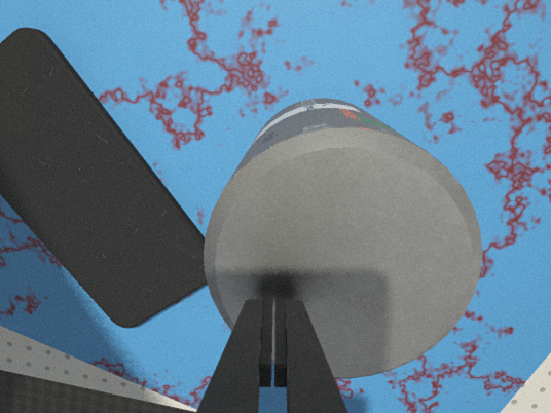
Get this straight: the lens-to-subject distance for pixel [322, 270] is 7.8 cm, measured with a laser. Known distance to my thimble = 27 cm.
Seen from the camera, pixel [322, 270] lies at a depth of 7.8 cm.
